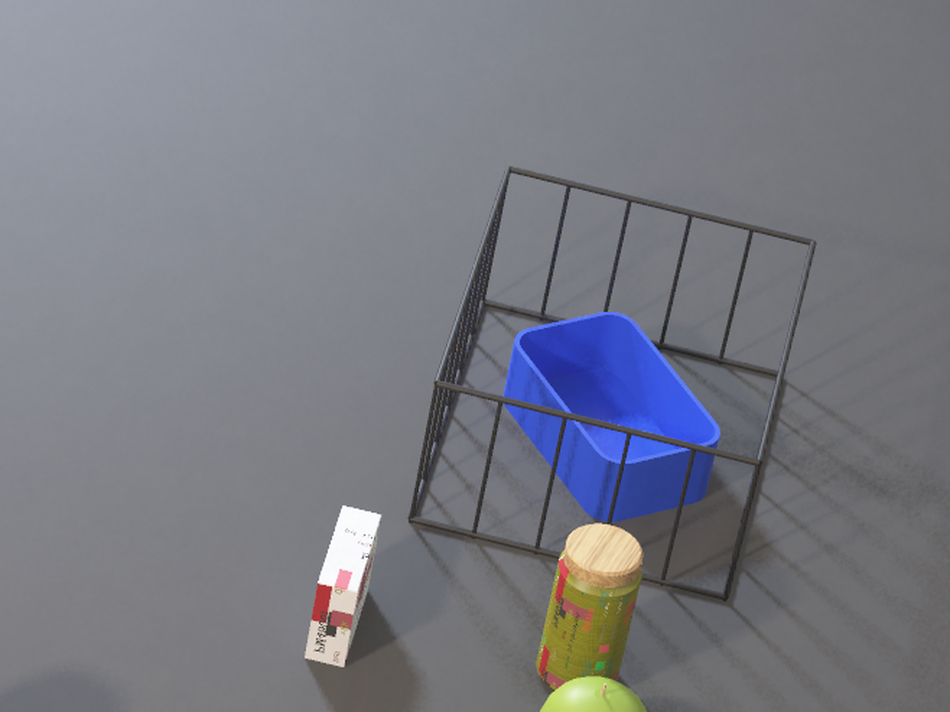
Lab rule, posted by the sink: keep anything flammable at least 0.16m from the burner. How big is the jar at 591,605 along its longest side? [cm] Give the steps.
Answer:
Distance from the camera ≈ 350.5 cm
Opposite edges: (576, 677), (609, 527)
Apparent size = √((609 − 576)² + (677 − 527)²) = 154 px
Focal length ≈ 4870 px
Physical size = distance from the camera × apparent size ÷ focal length = 350.5 × 154 ÷ 4870 = 11.1 cm
